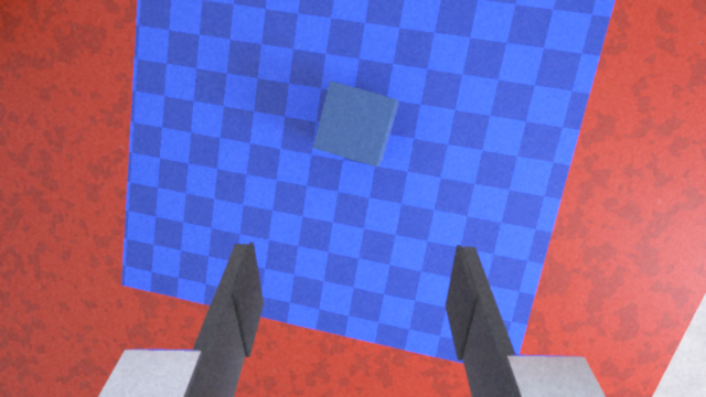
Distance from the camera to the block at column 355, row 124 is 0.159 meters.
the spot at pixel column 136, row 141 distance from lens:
0.204 meters
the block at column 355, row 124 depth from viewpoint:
0.159 meters
